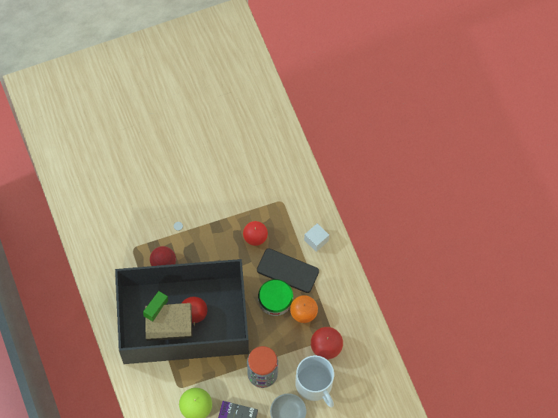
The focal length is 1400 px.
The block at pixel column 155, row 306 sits 328 centimetres from the camera.
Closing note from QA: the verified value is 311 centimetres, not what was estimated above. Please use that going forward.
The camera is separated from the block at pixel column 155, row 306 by 311 centimetres.
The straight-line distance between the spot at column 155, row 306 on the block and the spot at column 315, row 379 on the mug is 40 centimetres.
